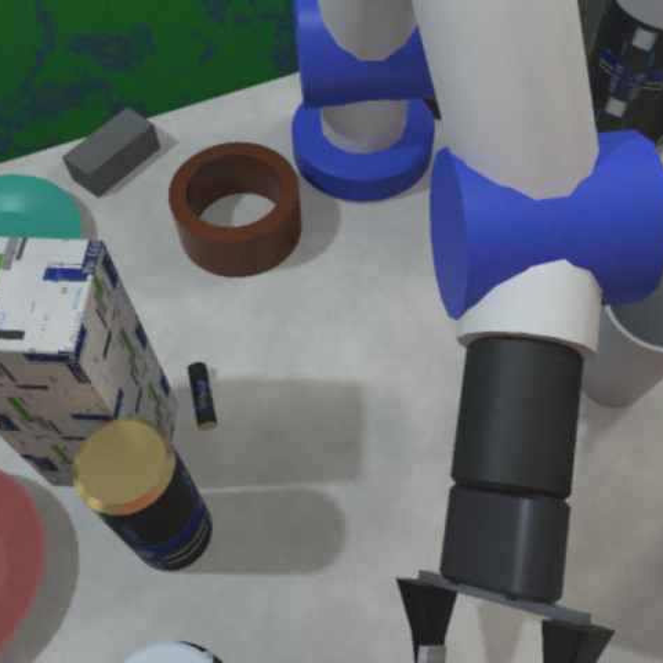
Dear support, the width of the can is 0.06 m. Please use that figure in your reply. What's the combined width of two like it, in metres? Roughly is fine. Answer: It works out to 0.12 m.
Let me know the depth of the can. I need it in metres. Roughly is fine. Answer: That's 0.43 m.
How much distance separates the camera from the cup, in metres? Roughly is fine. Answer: The camera is 0.6 m from the cup.
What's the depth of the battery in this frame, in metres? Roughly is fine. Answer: That's 0.62 m.
